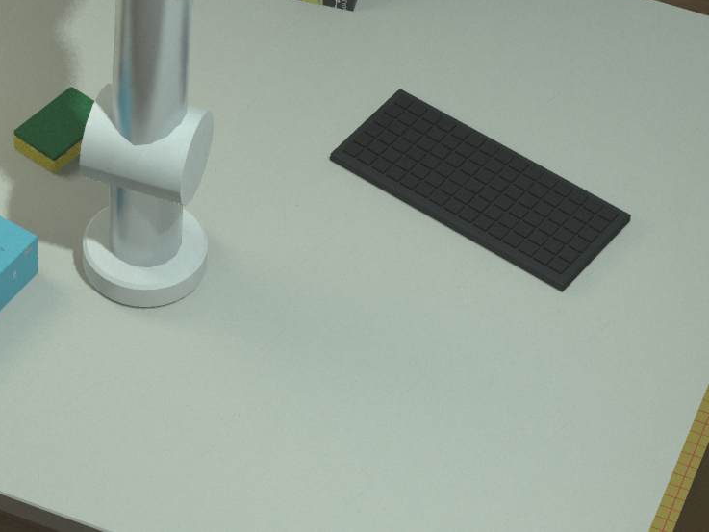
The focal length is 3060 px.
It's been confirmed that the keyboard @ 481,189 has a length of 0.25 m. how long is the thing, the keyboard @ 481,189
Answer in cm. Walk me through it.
Physical size ≈ 25.0 cm (given)
There's nothing to calculate: the length is 25.0 cm.
